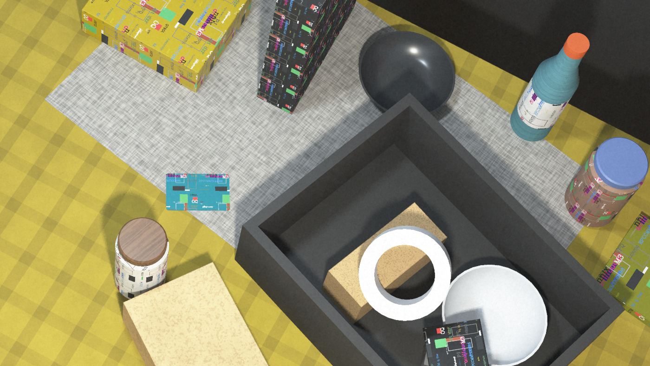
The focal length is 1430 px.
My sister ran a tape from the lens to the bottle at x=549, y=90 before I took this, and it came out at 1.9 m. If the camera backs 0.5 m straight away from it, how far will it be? 2.4 m
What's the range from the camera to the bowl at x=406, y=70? 2 m
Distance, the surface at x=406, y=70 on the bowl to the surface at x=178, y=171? 0.4 m
